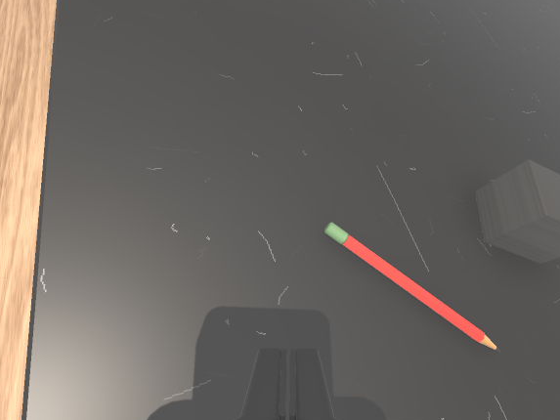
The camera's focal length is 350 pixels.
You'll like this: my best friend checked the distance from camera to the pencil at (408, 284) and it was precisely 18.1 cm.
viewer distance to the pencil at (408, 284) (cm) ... 18.1
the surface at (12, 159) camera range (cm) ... 74.5
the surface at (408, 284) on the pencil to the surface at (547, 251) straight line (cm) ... 12.1
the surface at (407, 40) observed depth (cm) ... 32.1
